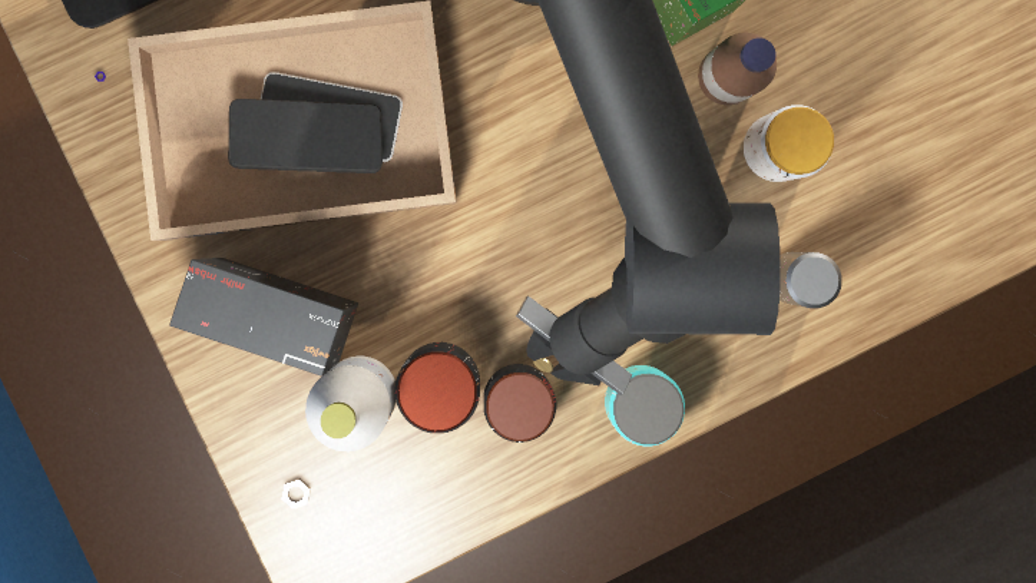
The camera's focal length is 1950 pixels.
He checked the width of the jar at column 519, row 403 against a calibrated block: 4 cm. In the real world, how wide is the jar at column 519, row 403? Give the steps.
Actual size ≈ 4.0 cm (from the question)
No estimate is needed, so the answer is 4.0 cm.
